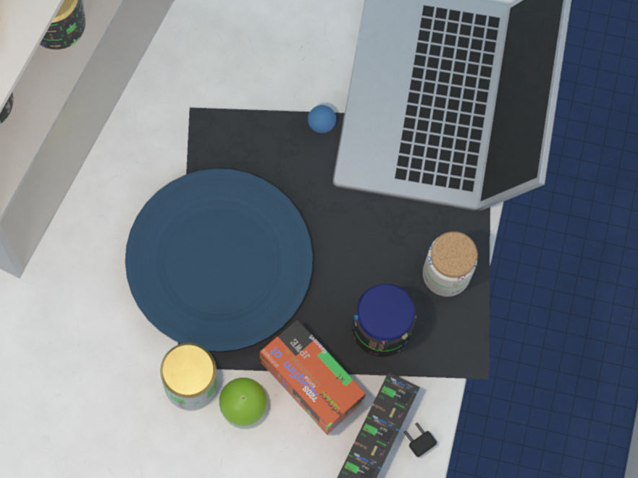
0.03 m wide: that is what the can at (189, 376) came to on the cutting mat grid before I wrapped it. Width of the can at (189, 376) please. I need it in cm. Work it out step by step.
Actual span ≈ 3.0 cm (from the question)
There's nothing to calculate: the width is 3.0 cm.
